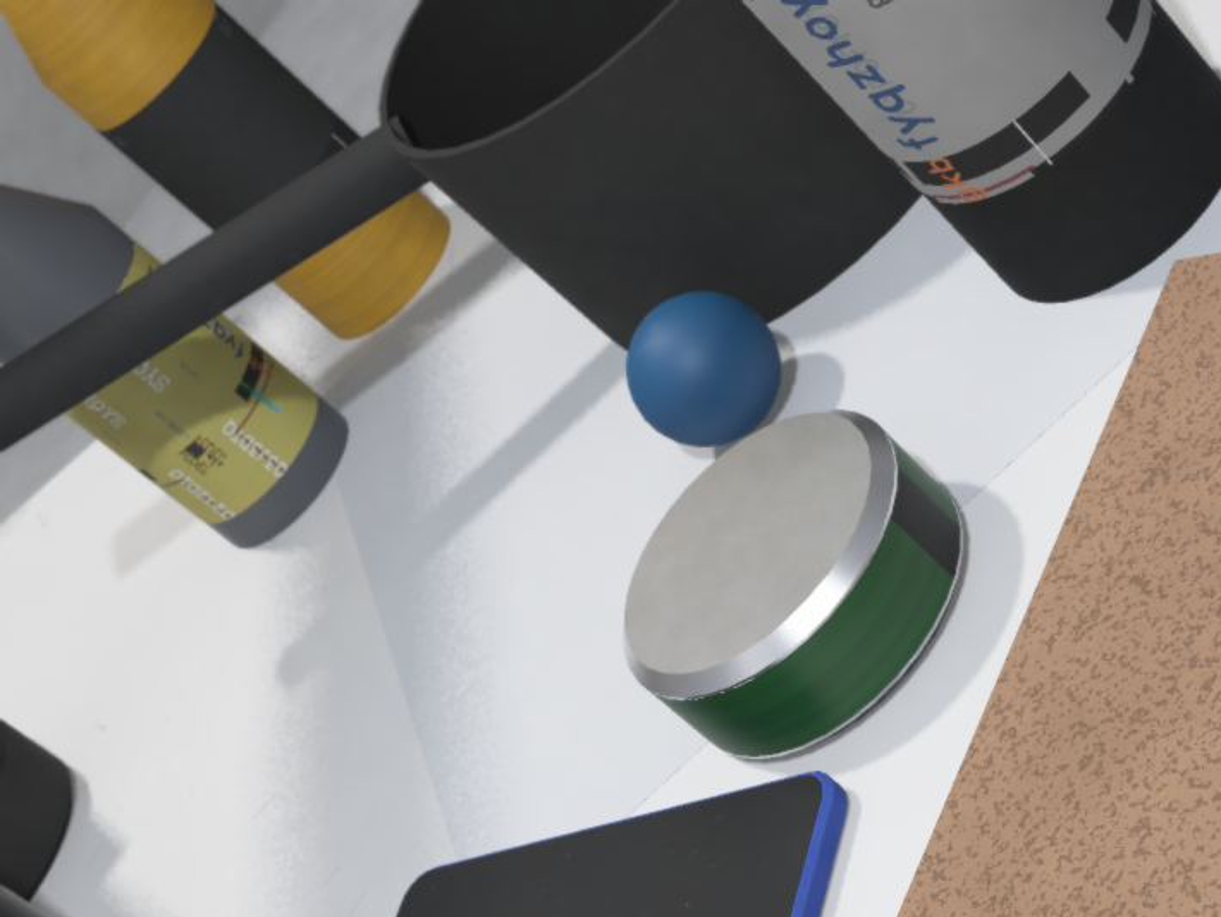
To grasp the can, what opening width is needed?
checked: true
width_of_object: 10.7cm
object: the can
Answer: 10.7cm
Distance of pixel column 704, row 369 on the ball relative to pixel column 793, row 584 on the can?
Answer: Roughly 14.8cm
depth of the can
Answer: Roughly 80.2cm
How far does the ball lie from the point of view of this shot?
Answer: Roughly 92.7cm
